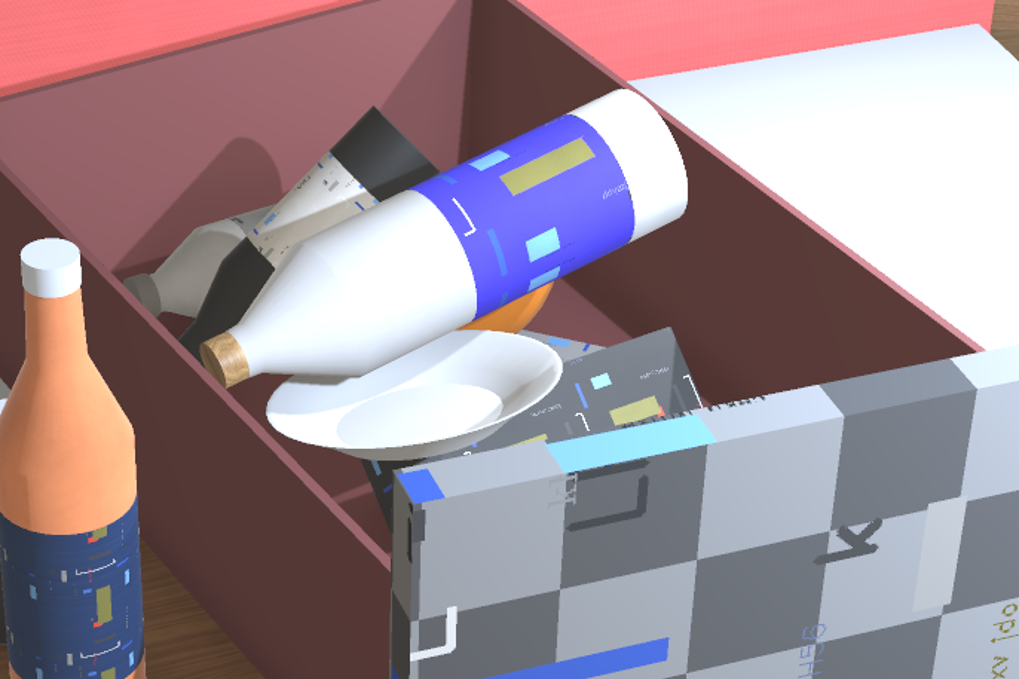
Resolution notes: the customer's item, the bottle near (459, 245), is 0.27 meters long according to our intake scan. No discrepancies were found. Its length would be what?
0.27 meters
